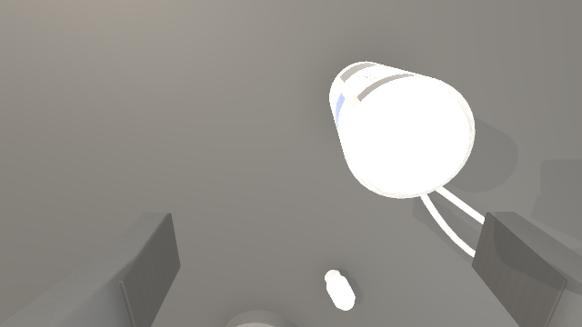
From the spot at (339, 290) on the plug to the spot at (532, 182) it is 20 centimetres.
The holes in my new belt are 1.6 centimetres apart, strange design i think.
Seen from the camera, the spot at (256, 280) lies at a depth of 32 centimetres.
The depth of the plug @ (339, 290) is 30 centimetres.
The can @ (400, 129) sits 12 centimetres from the camera.
